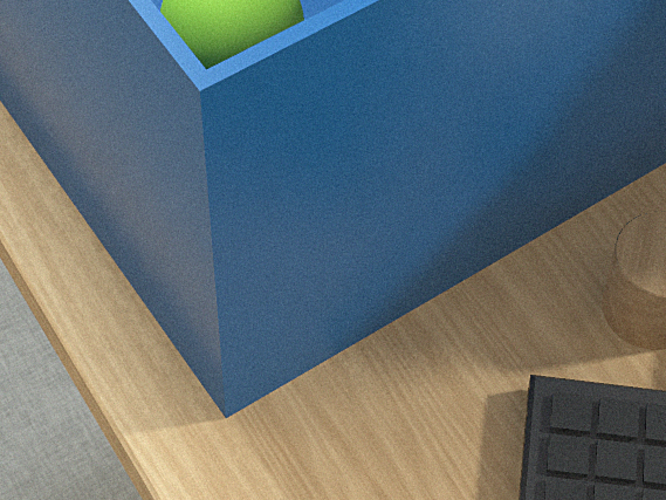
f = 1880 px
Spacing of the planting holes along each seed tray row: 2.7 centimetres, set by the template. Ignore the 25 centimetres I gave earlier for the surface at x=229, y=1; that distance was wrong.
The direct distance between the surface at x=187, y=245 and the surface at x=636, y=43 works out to 20 centimetres.
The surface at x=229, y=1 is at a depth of 81 centimetres.
